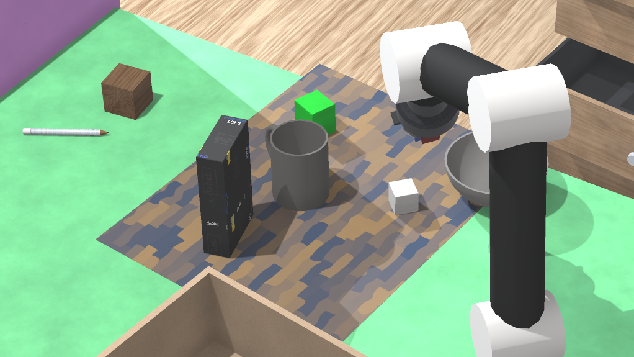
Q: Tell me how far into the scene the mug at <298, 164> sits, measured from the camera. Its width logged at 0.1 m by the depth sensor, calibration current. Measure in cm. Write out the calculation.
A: True size = 10.0 cm, as given
Edges: (271, 166), (328, 164)
Size in pixels = sqrt((328 - 271)**2 + (166 - 164)**2) = 57 px
Focal length ~ 1710 px
Distance from the camera = focal length * true size / size in pixels = 1710 * 10.0 / 57 = 300.0 cm
